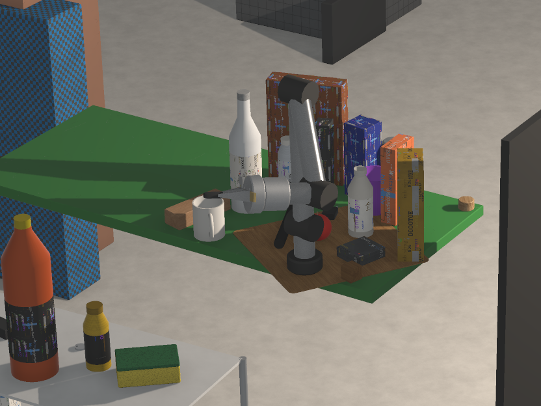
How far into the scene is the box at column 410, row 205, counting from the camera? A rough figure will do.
506 centimeters

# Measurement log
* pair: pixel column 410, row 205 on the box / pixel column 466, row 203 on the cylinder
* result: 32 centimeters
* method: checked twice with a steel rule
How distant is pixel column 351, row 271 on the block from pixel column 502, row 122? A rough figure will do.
272 centimeters

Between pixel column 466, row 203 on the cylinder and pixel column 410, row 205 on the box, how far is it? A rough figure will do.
32 centimeters

